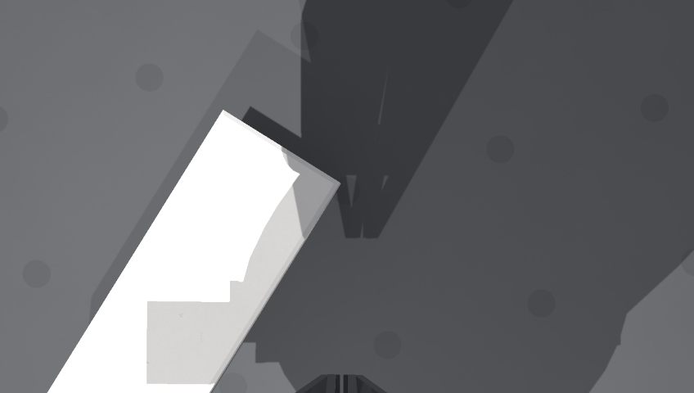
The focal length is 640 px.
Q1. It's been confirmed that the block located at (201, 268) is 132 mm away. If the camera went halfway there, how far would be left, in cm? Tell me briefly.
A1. Going by the figure you gave, it's 6.6 cm.

